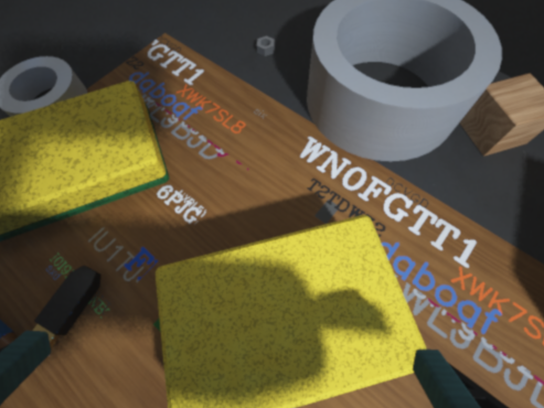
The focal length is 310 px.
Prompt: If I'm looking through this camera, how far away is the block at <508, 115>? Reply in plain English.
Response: The block at <508, 115> is at a depth of 17.2 cm.

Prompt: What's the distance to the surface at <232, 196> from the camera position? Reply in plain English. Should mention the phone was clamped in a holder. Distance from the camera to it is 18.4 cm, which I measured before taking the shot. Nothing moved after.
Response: Along the camera's viewing axis, the surface at <232, 196> is 18.4 cm out.

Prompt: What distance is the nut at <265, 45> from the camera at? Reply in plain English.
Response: The depth of the nut at <265, 45> is 23.8 cm.

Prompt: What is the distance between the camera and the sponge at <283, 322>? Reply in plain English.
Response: The range from the camera to the sponge at <283, 322> is 11.7 cm.

